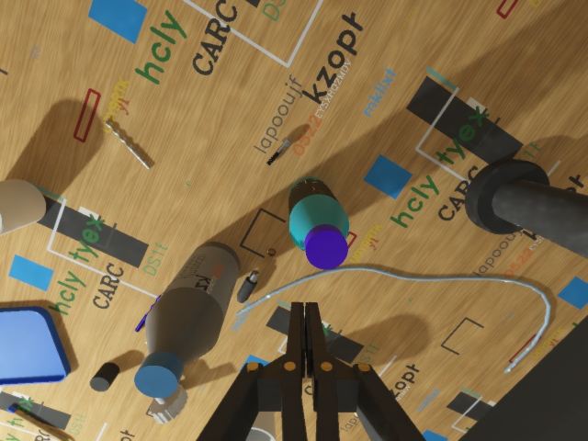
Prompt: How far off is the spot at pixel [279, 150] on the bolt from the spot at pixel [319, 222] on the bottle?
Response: 137 mm

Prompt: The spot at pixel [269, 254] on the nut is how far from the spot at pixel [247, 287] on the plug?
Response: 51 mm

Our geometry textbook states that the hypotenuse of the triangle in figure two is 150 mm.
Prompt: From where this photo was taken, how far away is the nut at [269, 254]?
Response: 365 mm

